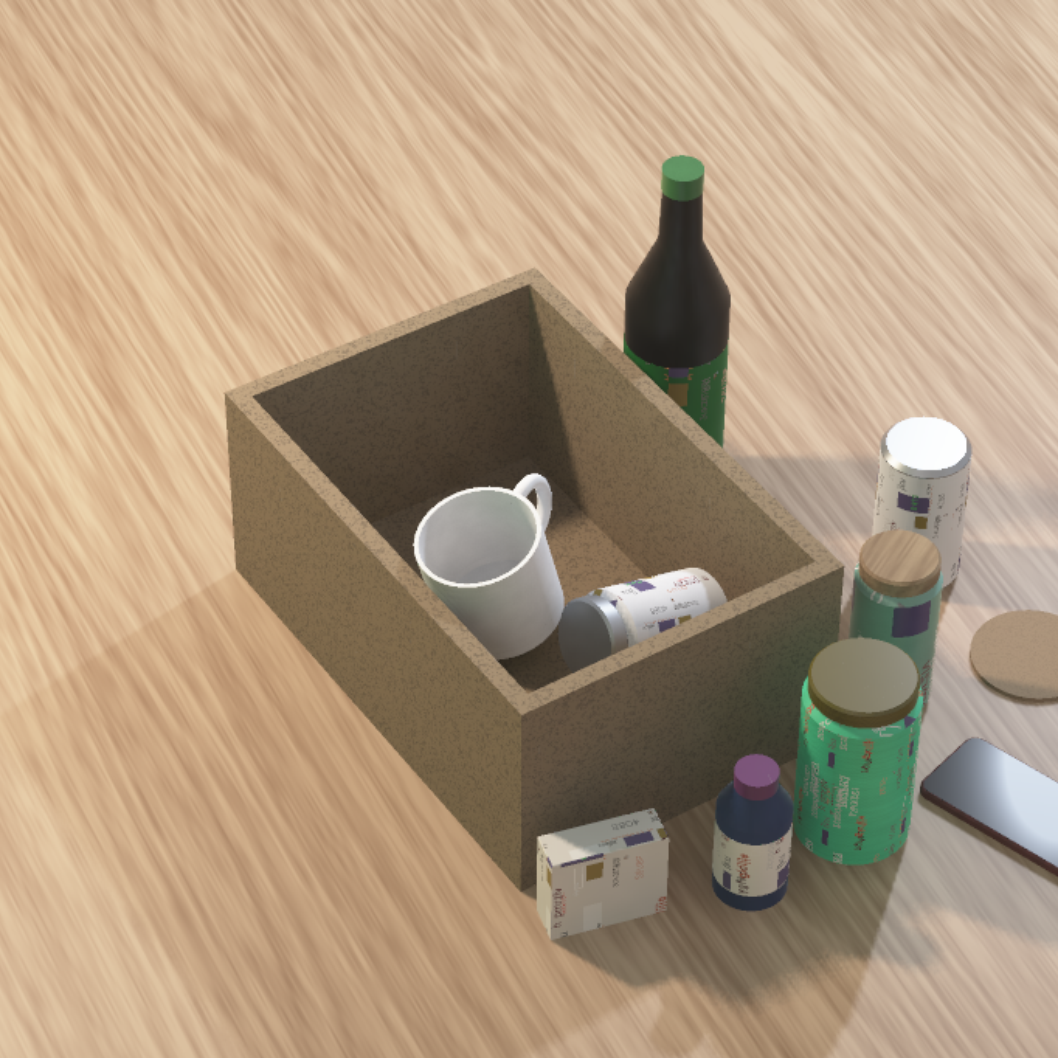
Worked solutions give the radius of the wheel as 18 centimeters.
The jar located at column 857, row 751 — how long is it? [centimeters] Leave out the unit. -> 16
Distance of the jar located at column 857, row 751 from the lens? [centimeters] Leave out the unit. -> 259
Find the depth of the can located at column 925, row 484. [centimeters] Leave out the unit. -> 279
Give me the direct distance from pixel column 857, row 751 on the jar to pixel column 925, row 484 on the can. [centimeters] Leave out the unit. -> 28
